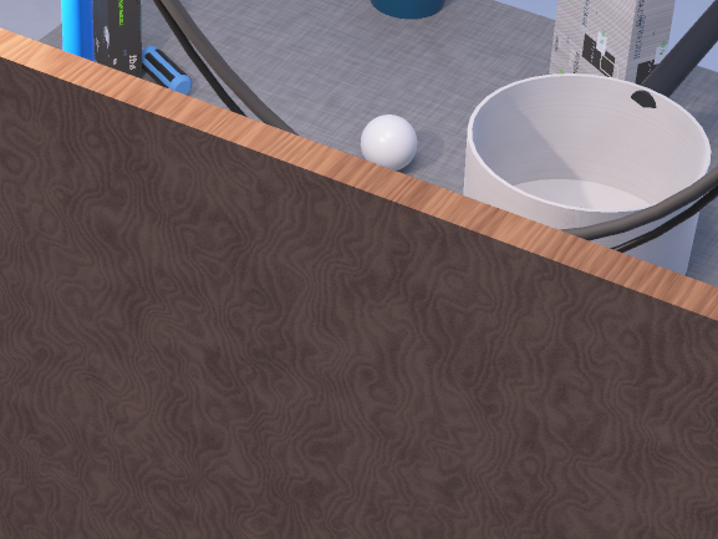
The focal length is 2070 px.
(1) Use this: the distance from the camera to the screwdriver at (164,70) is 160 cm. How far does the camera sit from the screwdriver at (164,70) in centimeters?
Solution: 160 cm.
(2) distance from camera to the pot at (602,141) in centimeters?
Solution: Approx. 151.4 cm.
